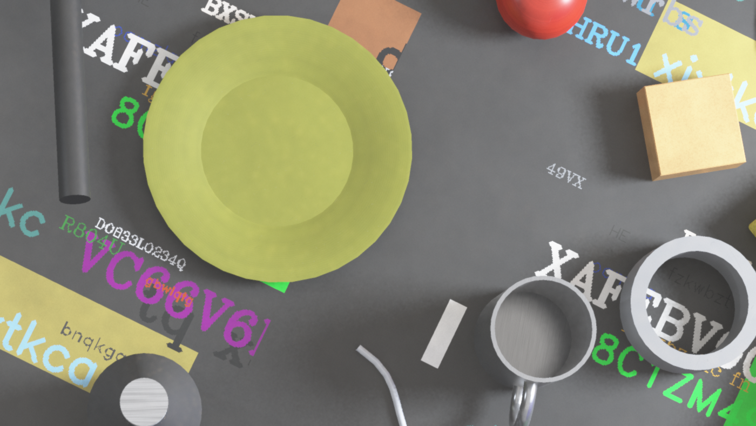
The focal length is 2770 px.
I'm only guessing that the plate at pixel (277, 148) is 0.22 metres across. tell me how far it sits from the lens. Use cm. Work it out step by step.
True size ~ 19.7 cm
Opposite edges: (143, 148), (411, 148)
Apparent size = 411 - 143 = 268 px
Depth = focal length * true size / apparent size = 2770 * 19.7 / 268 = 203.6 cm
